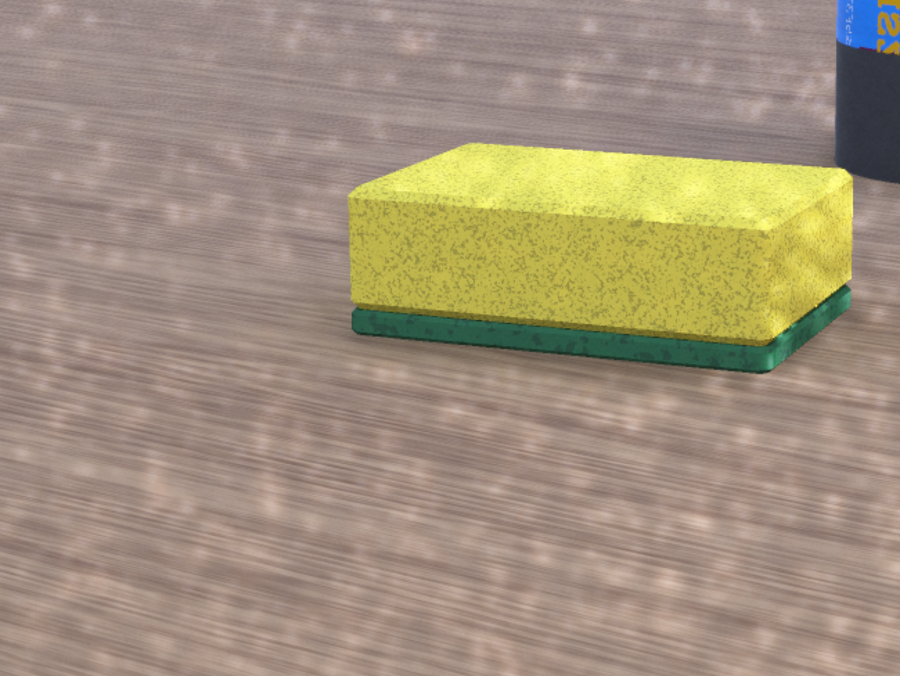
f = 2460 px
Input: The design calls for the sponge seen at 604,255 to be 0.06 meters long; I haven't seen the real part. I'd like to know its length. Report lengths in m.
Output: 0.119 meters.
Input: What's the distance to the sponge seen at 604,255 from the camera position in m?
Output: 0.548 meters.
